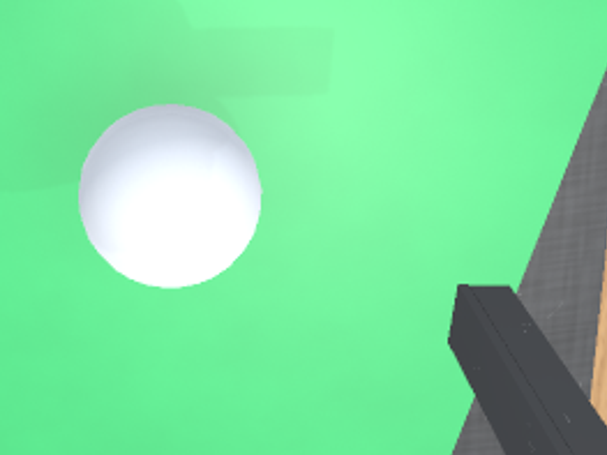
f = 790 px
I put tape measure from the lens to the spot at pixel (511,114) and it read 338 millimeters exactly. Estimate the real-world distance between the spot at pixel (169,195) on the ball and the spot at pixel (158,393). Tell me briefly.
It comes to 166 millimeters.

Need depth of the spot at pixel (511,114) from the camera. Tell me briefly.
The camera is 338 millimeters from the spot at pixel (511,114).

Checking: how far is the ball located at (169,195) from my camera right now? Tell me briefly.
The camera is 260 millimeters from the ball located at (169,195).

